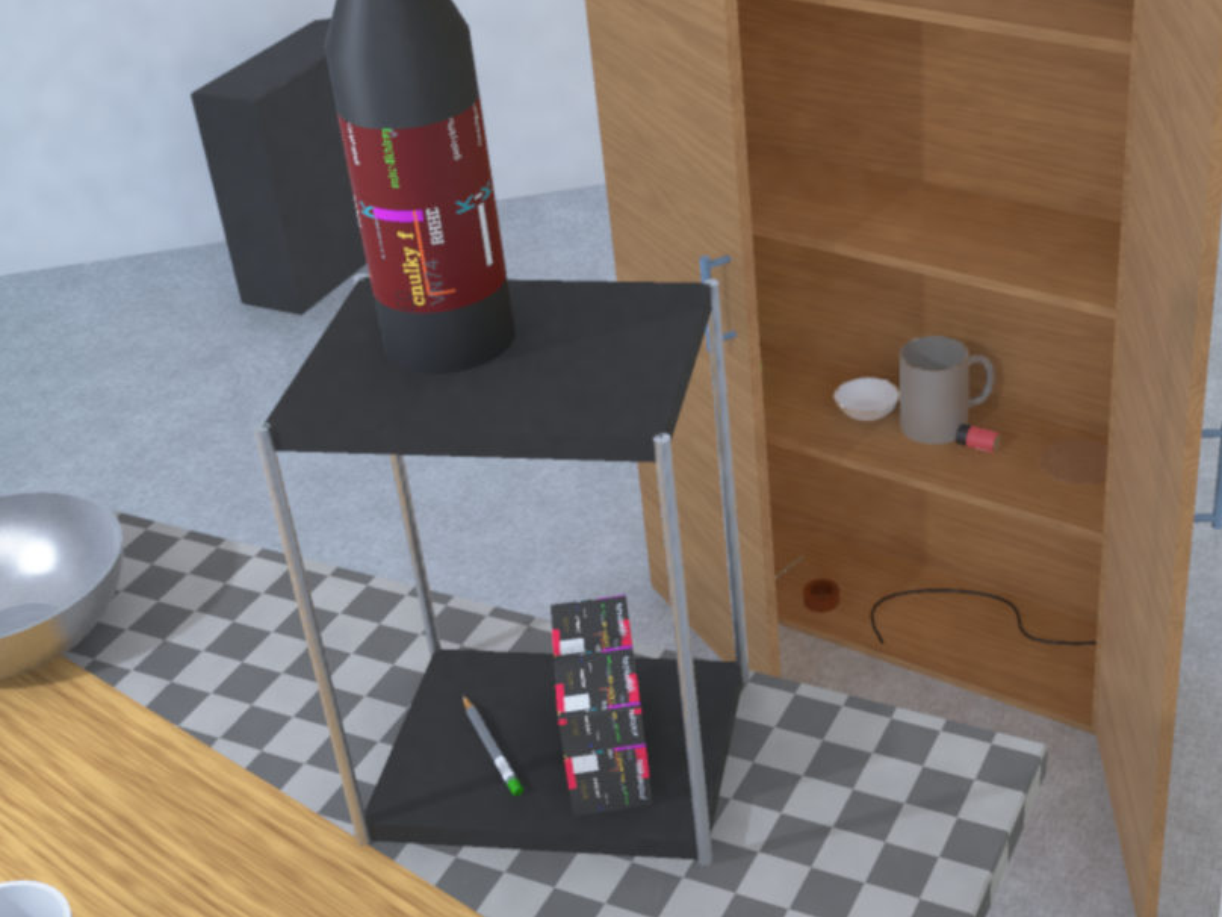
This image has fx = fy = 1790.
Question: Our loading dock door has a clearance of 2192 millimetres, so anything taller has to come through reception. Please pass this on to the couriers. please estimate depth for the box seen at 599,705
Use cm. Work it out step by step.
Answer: Actual span ~ 13.6 cm
Edge pixels: (585, 601), (612, 809)
Span in pixels = sqrt((612 - 585)**2 + (809 - 601)**2) = 210 px
Depth = focal length * actual span / span in pixels = 1790 * 13.6 / 210 = 115.9 cm
